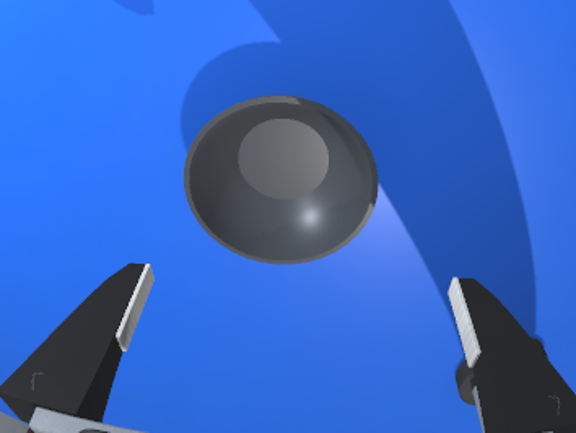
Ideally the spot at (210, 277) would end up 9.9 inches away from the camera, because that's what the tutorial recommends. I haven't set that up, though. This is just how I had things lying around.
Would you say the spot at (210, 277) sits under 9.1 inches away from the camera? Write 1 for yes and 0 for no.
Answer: 0
